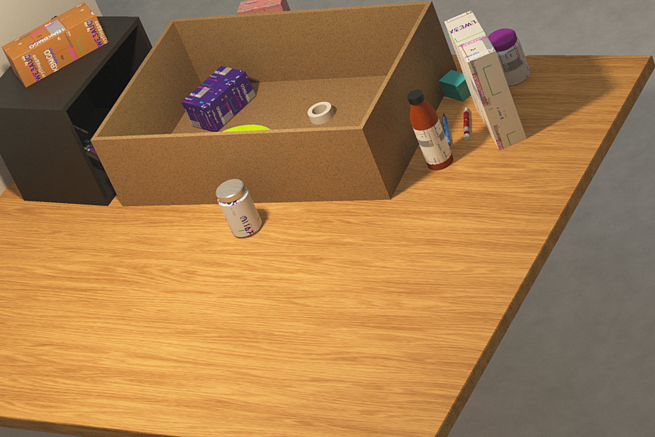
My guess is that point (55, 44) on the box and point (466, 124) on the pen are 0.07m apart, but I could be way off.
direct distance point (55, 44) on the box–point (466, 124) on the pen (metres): 0.84
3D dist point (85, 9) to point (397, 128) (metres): 0.72
